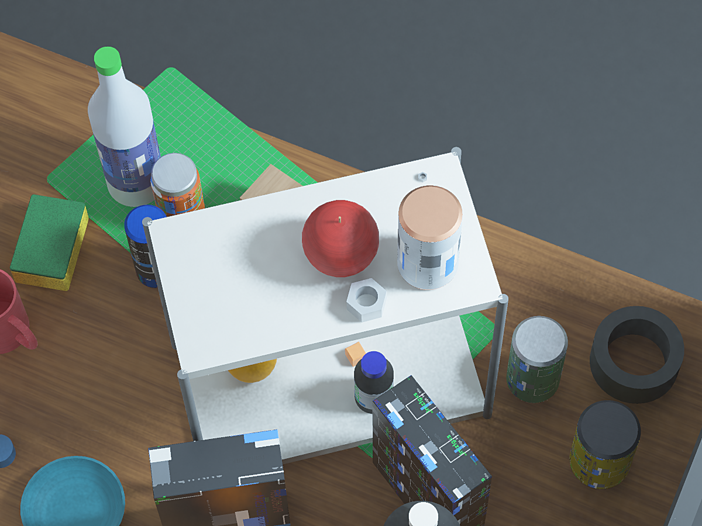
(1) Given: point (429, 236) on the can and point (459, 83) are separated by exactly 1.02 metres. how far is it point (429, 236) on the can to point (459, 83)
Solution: 1.02 metres
